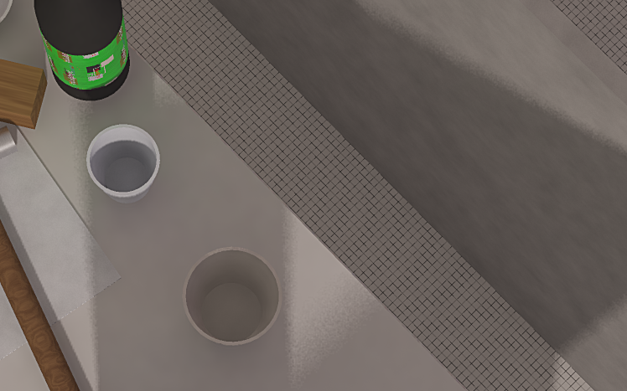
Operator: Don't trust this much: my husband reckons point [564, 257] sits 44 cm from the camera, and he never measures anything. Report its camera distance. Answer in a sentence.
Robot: Along the camera's viewing axis, point [564, 257] is 219 cm out.
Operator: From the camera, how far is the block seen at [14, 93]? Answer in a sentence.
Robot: The camera sees the block seen at [14, 93] at a depth of 178 cm.
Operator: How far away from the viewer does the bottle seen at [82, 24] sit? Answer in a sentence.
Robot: The distance between the lens and the bottle seen at [82, 24] is 164 cm.
